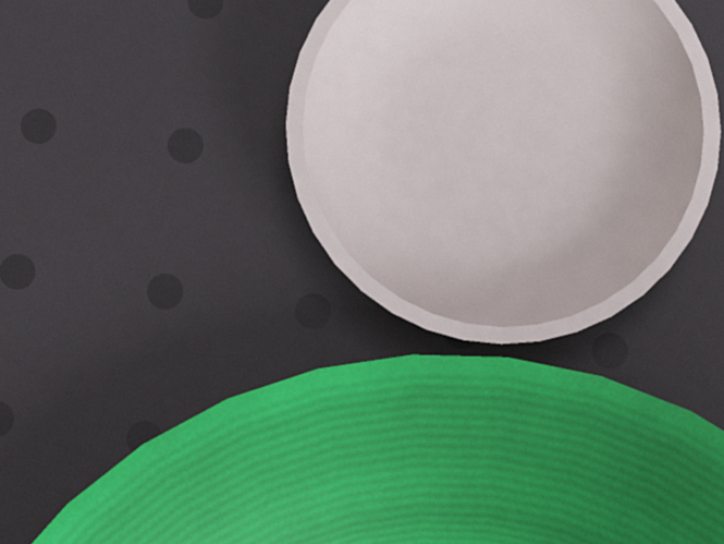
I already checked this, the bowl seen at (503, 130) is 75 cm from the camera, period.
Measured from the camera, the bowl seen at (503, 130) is 75 cm away.
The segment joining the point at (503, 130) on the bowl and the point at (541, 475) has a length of 6 cm.
